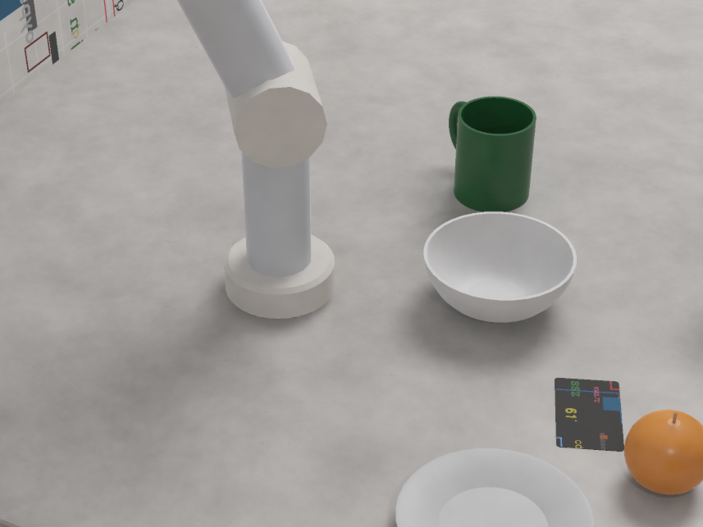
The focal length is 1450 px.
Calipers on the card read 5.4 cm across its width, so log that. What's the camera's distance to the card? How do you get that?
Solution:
True span ≈ 5.4 cm (given)
Opposite edges: (555, 414), (621, 414)
Apparent span = 621 - 555 = 66 px
Distance = focal length · true span / apparent span = 1450 · 5.4 / 66 = 118.6 cm
